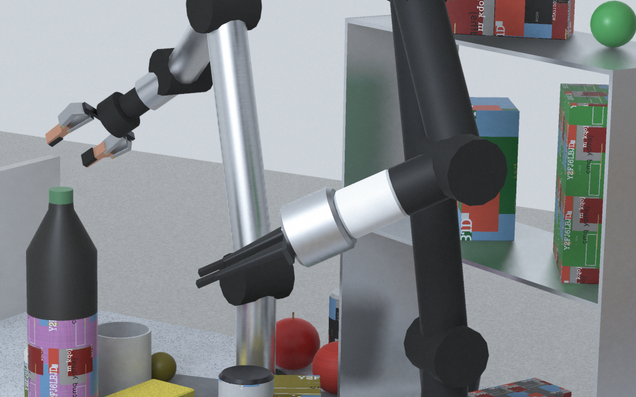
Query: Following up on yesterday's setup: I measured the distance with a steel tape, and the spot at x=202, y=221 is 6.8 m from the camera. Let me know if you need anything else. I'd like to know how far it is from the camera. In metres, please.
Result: 6.8 m, as you mentioned.
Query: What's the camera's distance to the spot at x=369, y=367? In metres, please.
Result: That's 2.5 m.
